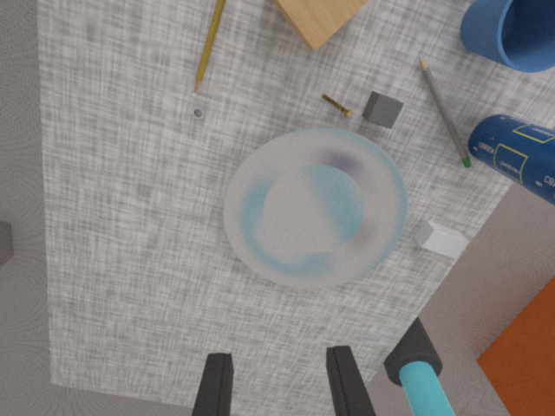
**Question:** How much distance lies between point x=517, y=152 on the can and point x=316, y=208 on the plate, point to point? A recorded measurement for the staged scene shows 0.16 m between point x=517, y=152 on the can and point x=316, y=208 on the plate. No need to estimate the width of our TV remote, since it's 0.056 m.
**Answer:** 0.16 m

